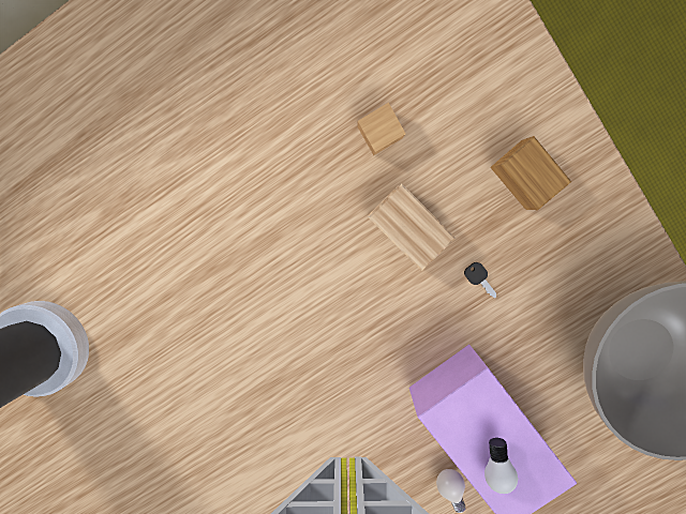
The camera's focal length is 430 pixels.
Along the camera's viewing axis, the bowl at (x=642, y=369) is 41 centimeters out.
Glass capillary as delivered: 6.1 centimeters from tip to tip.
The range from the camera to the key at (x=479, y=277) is 40 centimeters.
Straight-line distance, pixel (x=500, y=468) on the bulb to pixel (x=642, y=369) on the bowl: 18 centimeters.
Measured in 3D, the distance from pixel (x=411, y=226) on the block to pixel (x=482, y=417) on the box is 17 centimeters.
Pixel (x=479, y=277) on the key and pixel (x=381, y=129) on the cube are 16 centimeters apart.
